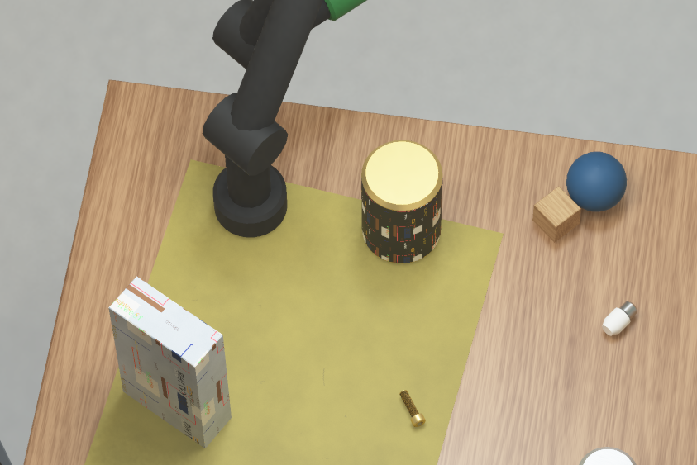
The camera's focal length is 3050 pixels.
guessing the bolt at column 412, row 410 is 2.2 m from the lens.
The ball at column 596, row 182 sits 2.8 m from the camera.
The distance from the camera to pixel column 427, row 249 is 2.8 m.
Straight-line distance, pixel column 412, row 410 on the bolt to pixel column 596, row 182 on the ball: 0.3 m.
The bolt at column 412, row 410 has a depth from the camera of 2.8 m.
